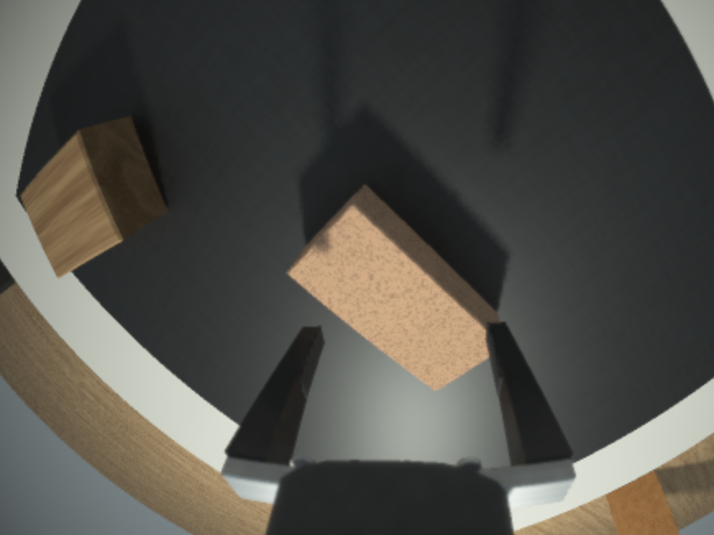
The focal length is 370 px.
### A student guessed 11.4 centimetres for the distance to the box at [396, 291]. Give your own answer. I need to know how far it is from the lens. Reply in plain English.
The range from the camera to the box at [396, 291] is 14.7 centimetres.

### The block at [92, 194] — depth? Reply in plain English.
Measured from the camera, the block at [92, 194] is 13.9 centimetres away.

